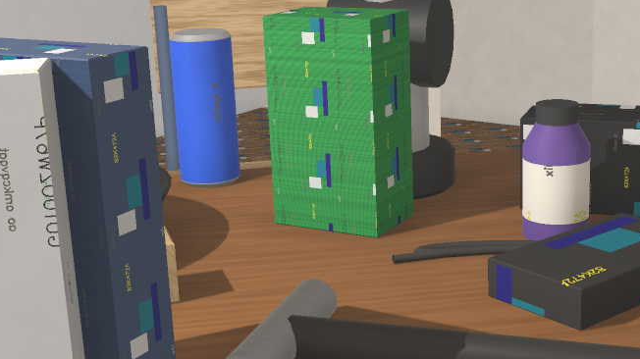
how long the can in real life about 13.7 cm
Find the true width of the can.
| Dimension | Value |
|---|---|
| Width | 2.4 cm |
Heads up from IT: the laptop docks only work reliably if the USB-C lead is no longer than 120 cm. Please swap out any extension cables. 2.4 cm
